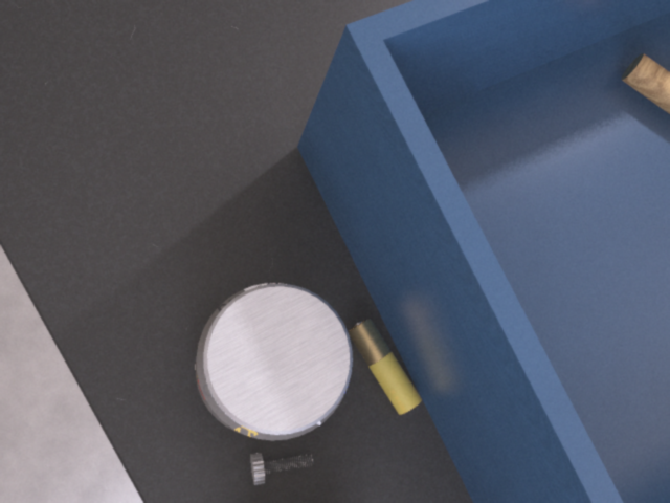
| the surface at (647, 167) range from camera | 0.571 meters |
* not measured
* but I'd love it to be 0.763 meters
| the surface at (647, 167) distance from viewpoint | 0.571 meters |
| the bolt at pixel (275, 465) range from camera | 0.459 meters |
